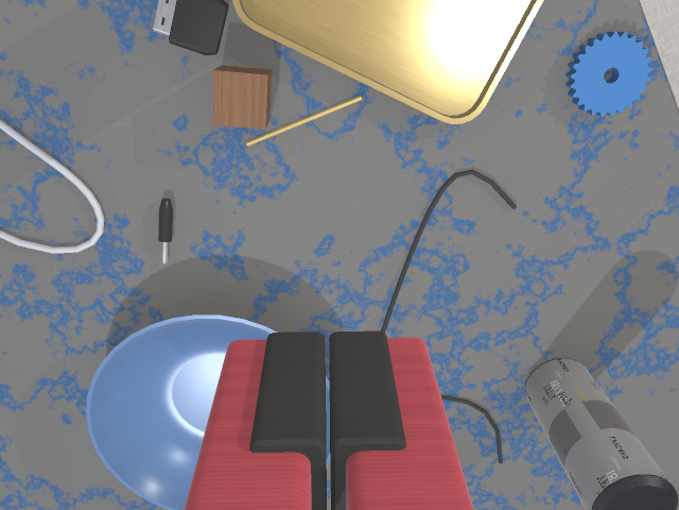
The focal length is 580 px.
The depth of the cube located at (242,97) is 35 cm.
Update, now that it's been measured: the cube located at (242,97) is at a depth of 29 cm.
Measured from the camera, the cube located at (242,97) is 29 cm away.
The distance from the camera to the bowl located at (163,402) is 39 cm.
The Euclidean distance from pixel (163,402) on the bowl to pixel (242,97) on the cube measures 21 cm.
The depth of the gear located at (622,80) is 31 cm.
